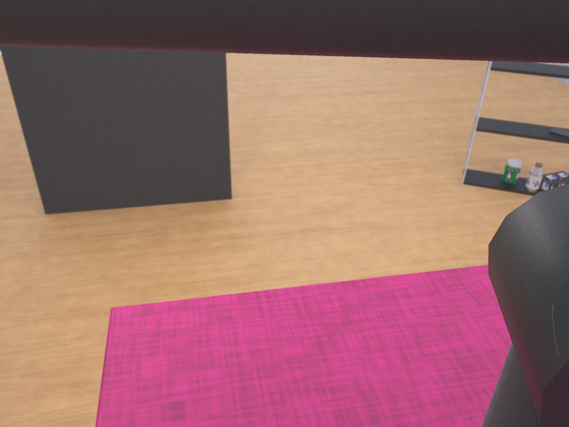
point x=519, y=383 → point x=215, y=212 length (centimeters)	206.9
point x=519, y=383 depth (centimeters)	15.1
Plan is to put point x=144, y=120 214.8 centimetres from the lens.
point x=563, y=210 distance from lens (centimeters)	14.4
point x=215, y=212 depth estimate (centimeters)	218.6
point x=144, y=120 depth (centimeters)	200.7
